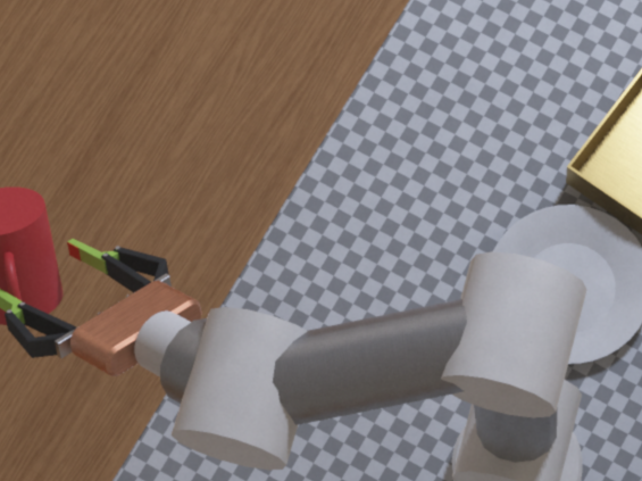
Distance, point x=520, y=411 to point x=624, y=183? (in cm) 62 centimeters.
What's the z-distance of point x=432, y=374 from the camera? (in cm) 212 centimeters.
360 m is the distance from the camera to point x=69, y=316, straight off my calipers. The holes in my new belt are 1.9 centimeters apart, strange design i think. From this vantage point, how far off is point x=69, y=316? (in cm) Roughly 356 centimeters. The 360 m figure must have the wrong number or unit.
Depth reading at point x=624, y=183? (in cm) 271 centimeters.
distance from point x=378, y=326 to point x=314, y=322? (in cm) 55 centimeters.
